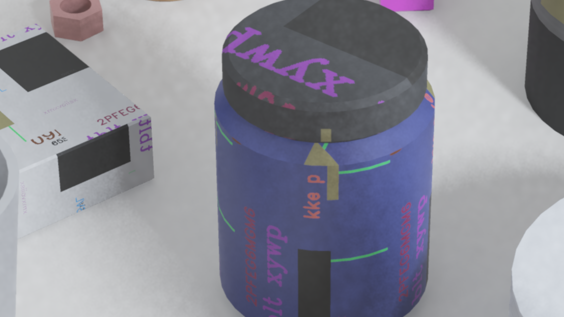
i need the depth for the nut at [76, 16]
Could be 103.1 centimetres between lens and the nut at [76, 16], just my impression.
85.5 centimetres
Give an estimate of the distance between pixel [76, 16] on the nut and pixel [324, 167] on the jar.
21.8 centimetres
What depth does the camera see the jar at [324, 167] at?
66.6 centimetres
